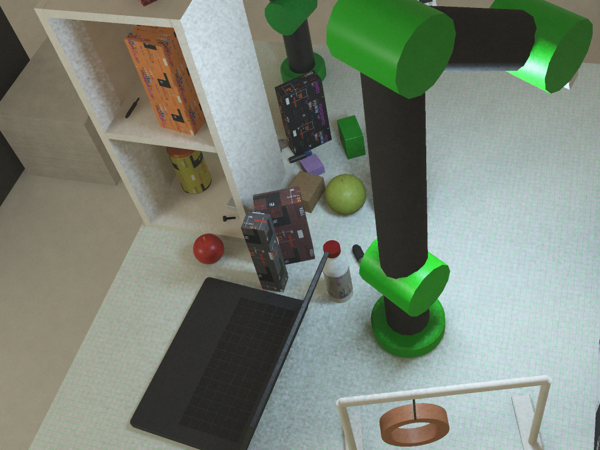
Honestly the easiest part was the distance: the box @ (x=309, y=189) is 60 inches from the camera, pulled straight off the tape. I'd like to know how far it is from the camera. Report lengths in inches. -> 60 inches
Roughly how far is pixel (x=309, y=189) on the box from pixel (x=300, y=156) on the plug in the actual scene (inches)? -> approximately 5 inches
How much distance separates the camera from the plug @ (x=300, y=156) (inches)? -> approximately 64 inches
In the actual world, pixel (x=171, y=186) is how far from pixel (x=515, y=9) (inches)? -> approximately 36 inches
